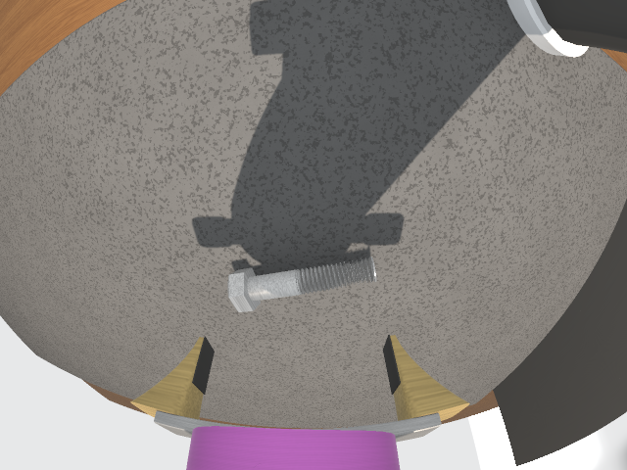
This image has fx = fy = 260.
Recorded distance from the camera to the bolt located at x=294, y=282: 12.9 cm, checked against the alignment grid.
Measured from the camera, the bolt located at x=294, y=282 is 12.9 cm away.
